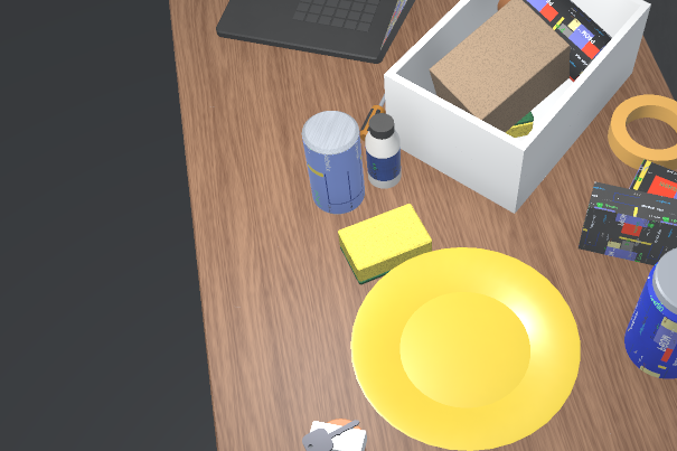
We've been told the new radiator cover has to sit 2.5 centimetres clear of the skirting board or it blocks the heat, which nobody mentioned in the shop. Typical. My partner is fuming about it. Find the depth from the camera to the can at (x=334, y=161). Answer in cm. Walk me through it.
Real size ≈ 6.3 cm
Opposite edges: (307, 164), (361, 159)
Size in pixels = √((361 − 307)² + (164 − 159)²) = 54 px
Focal length ≈ 880 px
Depth = focal length × real size ÷ size in pixels = 880 × 6.3 ÷ 54 = 102.7 cm
